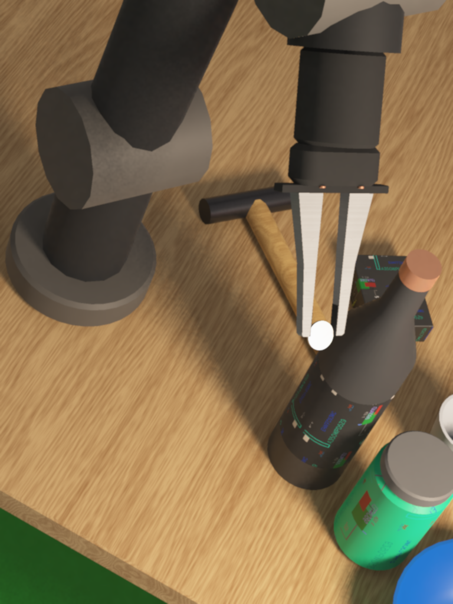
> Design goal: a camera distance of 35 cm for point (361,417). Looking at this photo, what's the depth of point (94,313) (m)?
roughly 1.53 m
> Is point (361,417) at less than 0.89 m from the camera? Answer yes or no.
no
